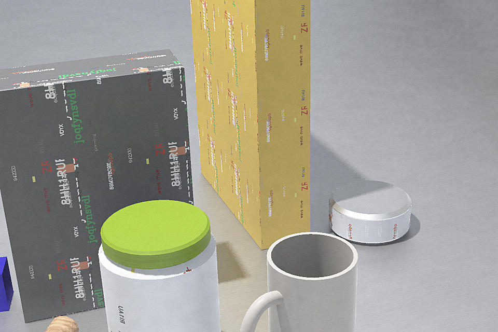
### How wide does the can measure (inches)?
3.3 inches.

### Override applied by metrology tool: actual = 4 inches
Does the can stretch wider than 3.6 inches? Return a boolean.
True

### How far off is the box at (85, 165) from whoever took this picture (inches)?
31.6 inches.

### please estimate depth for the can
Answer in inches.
38.1 inches.

